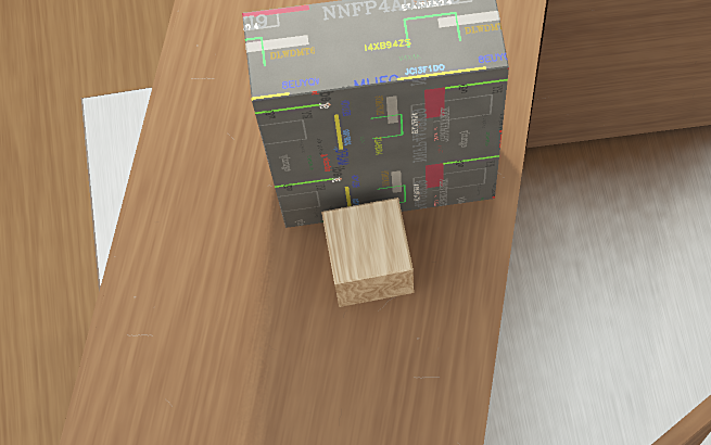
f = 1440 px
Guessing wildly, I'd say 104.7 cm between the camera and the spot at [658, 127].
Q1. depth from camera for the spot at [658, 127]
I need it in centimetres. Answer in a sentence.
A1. I'd estimate 136 cm.

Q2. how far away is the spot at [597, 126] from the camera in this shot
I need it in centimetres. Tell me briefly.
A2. Somewhere near 134.1 cm.

